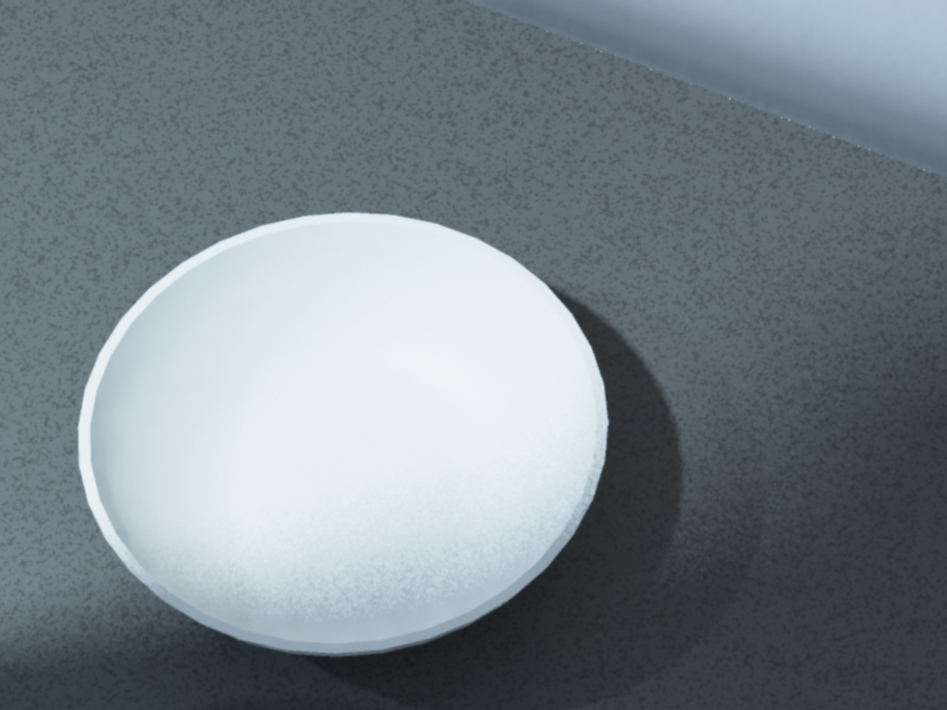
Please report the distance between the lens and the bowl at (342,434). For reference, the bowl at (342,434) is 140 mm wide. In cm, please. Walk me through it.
Real size = 14.0 cm (from the question)
Edge pixels: (79, 435), (605, 435)
Apparent size = 605 - 79 = 526 px
Focal length: about 3710 px
Distance from the camera = focal length * real size / apparent size = 3710 * 14.0 / 526 = 98.7 cm
